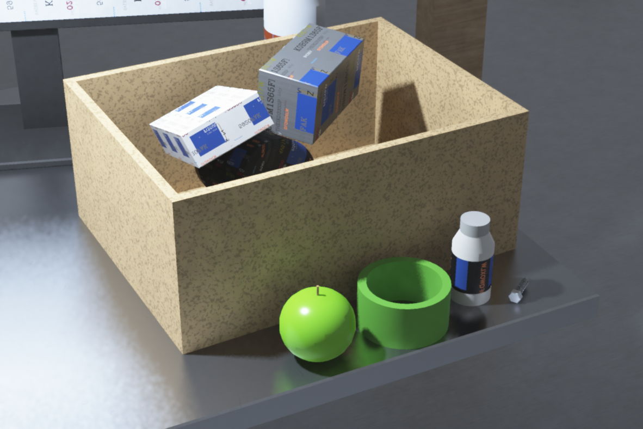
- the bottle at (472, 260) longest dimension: 0.099 metres
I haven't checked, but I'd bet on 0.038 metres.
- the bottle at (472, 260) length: 0.099 metres
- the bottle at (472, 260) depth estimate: 1.228 metres
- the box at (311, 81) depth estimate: 1.269 metres
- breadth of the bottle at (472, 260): 0.043 metres
